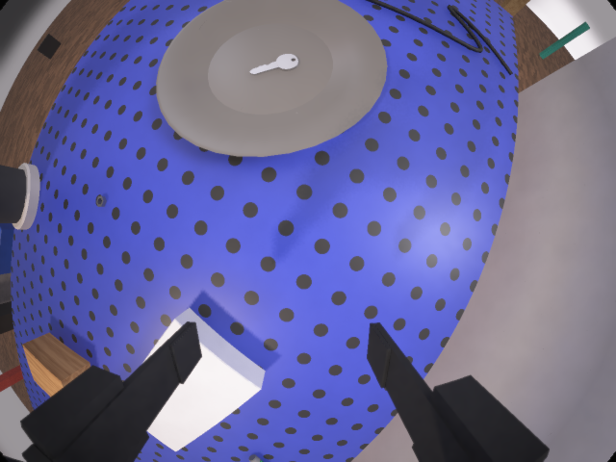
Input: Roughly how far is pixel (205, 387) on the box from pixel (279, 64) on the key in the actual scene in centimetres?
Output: approximately 26.5 cm
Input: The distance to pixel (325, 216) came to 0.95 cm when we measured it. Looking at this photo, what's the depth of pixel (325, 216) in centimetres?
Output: I think there's been a mix-up: it looks like 17 cm, not 0.95 cm.
